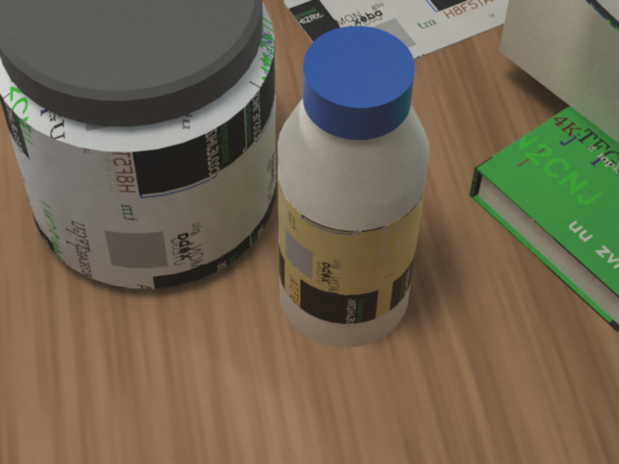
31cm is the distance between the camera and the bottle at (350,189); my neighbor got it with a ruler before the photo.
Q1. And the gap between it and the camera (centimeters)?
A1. 31

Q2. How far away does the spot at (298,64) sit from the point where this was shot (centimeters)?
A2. 43.8

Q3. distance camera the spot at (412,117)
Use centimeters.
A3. 31.2

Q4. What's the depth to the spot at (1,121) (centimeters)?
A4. 42.1

